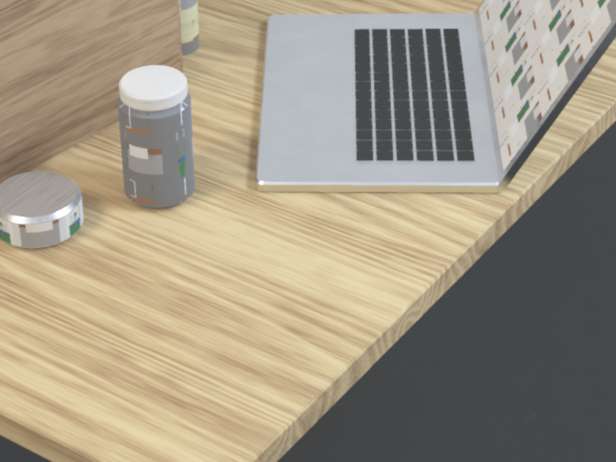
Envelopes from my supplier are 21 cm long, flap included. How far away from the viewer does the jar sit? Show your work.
True span ~ 6.6 cm
Endpoints: (120, 138), (192, 135)
Span in pixels = sqrt((192 - 120)**2 + (138 - 135)**2) = 72 px
Focal length ~ 1640 px
Depth = focal length * true span / span in pixels = 1640 * 6.6 / 72 = 150.3 cm
